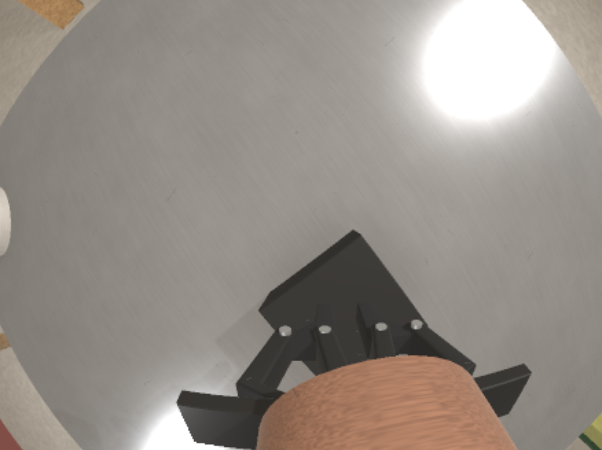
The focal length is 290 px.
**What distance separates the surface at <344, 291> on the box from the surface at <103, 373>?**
262mm

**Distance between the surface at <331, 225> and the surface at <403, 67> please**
132mm

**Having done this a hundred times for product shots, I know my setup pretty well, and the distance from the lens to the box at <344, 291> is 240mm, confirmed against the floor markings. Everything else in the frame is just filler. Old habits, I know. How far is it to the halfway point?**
120mm

